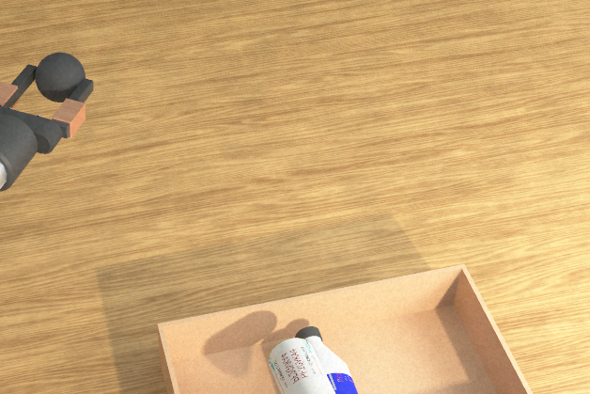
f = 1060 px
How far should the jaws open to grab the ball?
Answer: Approximately 49 mm.
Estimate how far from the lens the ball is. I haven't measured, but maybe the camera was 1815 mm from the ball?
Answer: Approximately 1178 mm.
